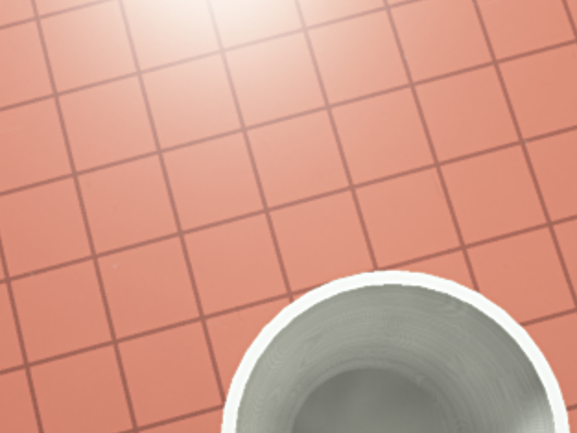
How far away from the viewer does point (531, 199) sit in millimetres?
285
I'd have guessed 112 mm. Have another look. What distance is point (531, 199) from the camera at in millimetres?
285
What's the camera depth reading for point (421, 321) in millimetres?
220
